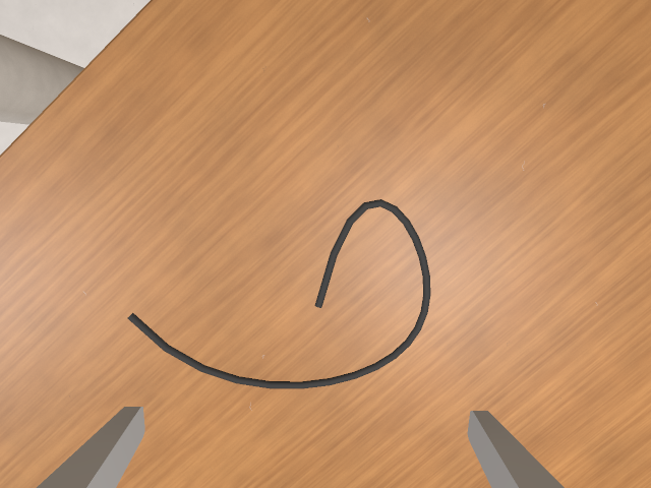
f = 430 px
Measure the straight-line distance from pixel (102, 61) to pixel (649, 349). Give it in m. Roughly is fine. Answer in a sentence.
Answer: The distance is about 0.49 metres.
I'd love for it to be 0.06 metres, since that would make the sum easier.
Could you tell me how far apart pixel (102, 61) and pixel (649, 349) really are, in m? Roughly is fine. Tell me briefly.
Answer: About 0.49 metres apart.
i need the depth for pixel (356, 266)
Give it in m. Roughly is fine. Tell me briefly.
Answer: 0.34 metres, roughly.
